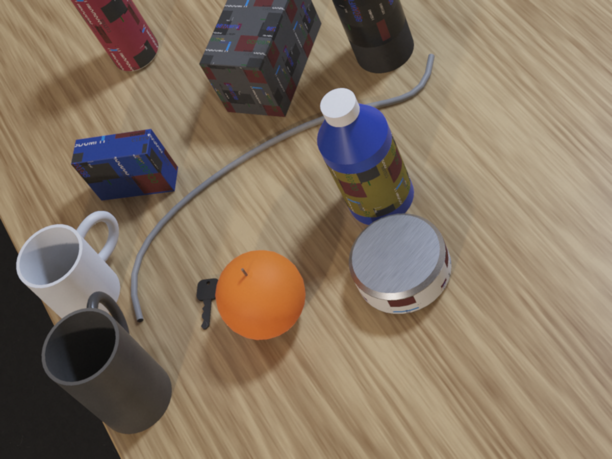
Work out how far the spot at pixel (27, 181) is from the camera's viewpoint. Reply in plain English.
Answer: Maybe 117.9 cm.
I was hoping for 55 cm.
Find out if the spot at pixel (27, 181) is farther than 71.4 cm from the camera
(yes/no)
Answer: Yes.
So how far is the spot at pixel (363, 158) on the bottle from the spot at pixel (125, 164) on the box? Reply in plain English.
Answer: The distance is about 26.4 cm.
